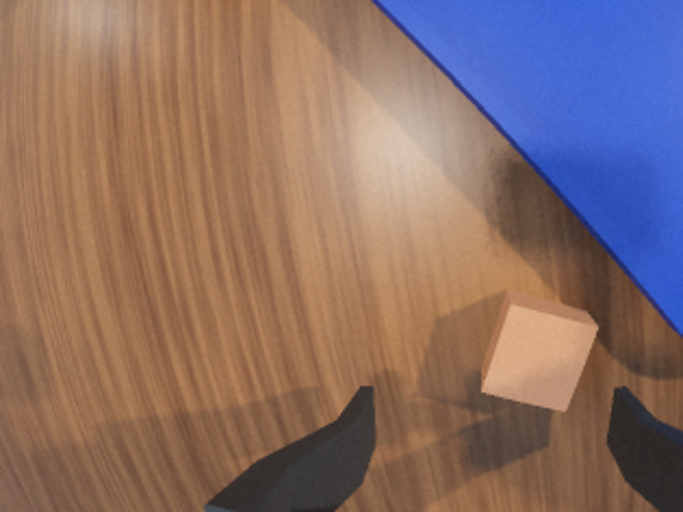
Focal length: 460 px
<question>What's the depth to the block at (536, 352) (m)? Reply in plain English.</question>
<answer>Estimated at 0.131 m.</answer>
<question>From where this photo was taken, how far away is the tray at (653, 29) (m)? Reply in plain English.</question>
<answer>About 0.115 m.</answer>
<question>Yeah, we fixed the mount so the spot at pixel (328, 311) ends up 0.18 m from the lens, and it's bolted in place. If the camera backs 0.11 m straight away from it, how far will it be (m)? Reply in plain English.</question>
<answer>Going by the figure you gave, it's 0.29 m.</answer>
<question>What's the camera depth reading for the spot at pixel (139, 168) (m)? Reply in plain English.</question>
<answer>0.197 m.</answer>
